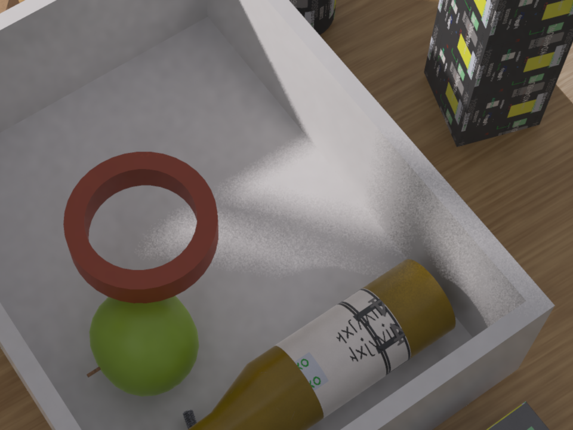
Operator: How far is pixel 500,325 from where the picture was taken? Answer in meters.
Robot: 0.734 m
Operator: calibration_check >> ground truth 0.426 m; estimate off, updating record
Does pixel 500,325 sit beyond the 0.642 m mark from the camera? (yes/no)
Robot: No
